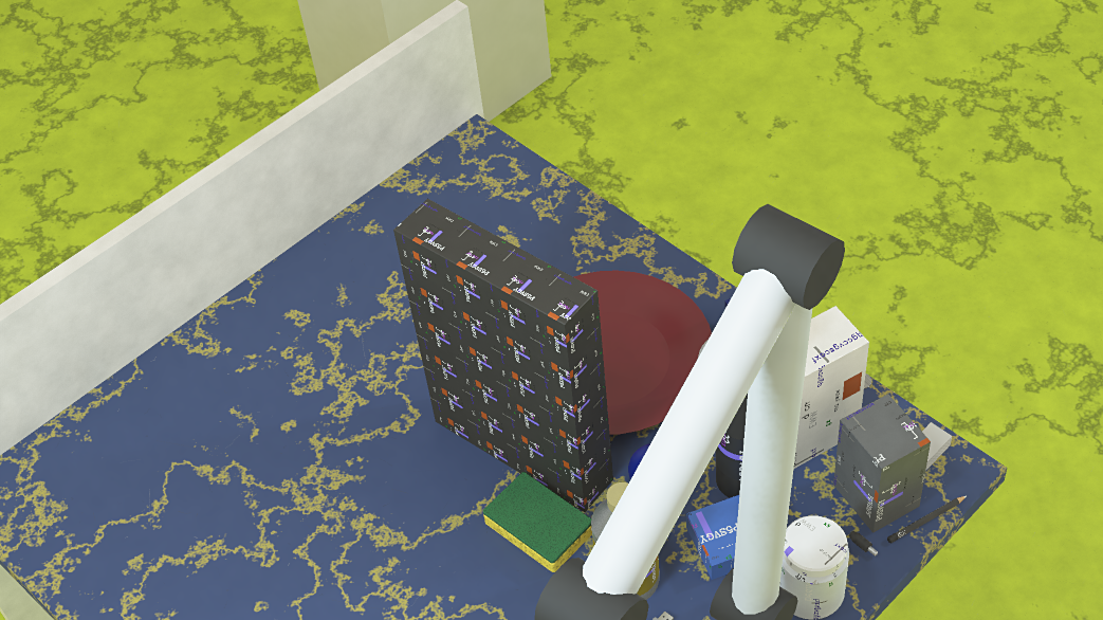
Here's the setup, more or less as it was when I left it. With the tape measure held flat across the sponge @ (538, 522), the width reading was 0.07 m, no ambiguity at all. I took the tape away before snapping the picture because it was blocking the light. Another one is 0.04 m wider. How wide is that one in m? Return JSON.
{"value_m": 0.11}
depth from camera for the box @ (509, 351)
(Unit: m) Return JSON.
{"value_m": 1.65}
